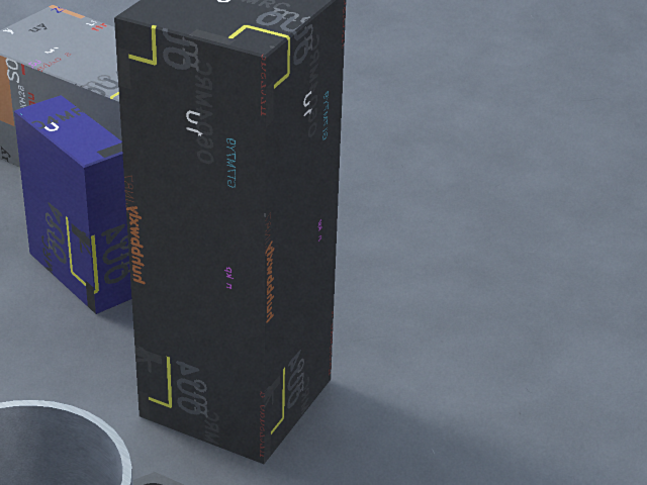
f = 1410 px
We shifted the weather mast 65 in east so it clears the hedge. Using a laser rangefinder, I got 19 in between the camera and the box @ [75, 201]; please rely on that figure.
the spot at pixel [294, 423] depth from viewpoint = 18 in
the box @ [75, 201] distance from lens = 19 in
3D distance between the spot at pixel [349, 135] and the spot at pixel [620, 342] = 7 in
